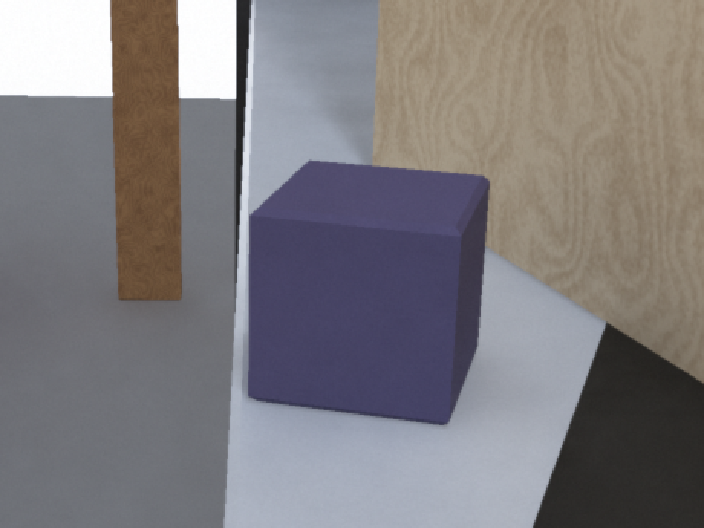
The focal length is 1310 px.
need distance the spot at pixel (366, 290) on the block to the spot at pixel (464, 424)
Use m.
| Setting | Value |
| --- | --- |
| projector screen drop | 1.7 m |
approx. 0.03 m

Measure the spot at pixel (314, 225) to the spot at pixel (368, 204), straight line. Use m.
approx. 0.012 m

